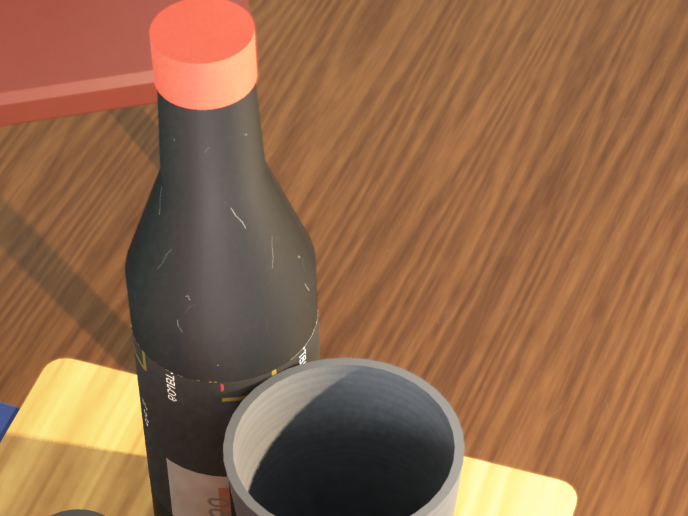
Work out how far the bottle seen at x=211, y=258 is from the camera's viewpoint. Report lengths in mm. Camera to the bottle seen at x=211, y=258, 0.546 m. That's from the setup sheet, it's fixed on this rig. 546 millimetres
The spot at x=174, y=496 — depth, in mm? around 606 millimetres
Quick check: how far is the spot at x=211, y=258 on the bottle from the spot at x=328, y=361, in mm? around 46 millimetres
